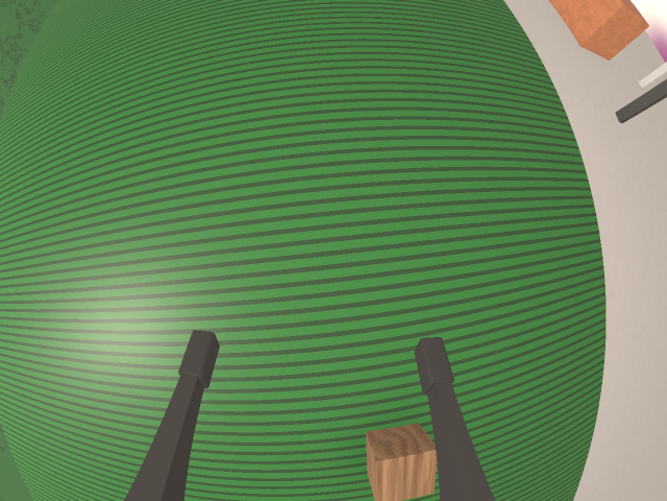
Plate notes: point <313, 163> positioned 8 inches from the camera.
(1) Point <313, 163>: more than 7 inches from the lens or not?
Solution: yes
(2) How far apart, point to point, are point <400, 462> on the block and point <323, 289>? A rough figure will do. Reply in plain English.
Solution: I get 5 inches.
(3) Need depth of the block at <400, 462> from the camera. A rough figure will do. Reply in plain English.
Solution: It's 6 inches away.
